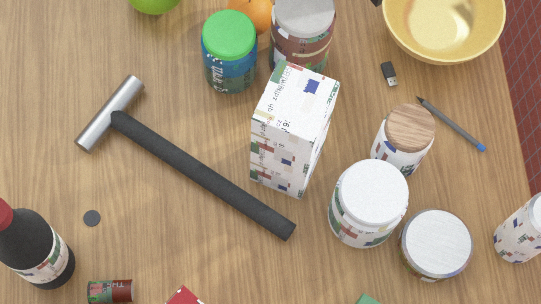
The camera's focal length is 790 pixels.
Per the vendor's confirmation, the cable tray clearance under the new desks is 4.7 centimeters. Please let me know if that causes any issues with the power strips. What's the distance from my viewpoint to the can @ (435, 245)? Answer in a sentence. It's about 92 centimeters away.
